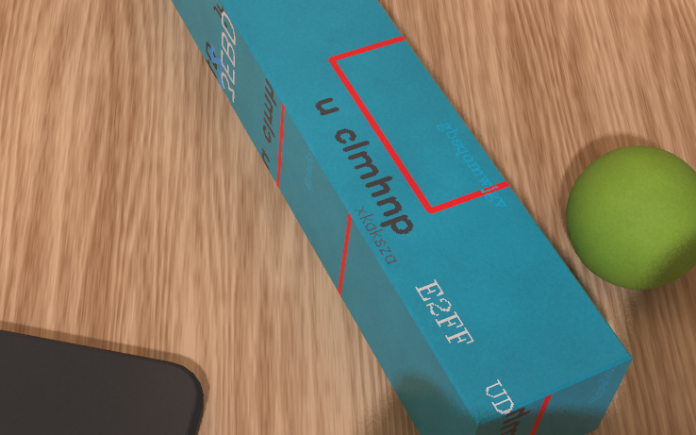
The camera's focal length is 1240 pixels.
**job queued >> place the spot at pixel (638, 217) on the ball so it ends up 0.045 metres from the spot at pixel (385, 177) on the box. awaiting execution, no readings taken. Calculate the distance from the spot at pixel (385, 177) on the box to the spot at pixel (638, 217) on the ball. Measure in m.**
0.067

